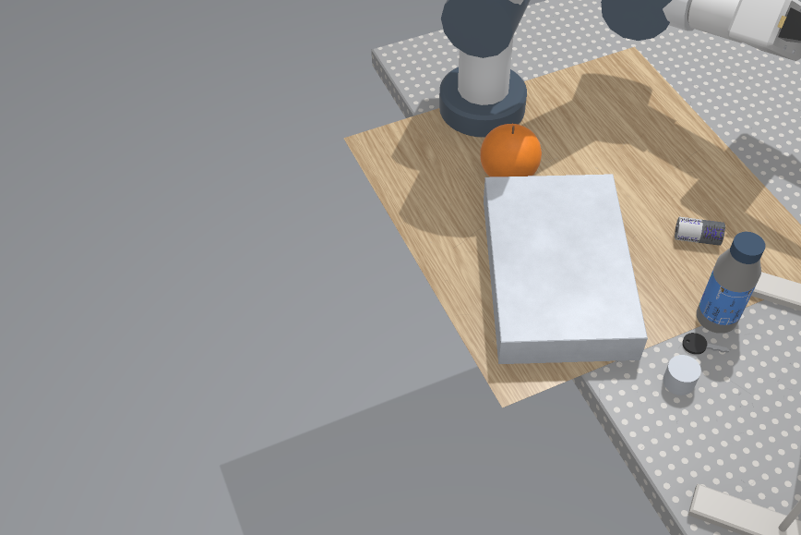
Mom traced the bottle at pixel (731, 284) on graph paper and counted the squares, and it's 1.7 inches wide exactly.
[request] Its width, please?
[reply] 1.7 inches
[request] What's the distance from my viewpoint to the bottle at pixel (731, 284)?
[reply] 35.2 inches
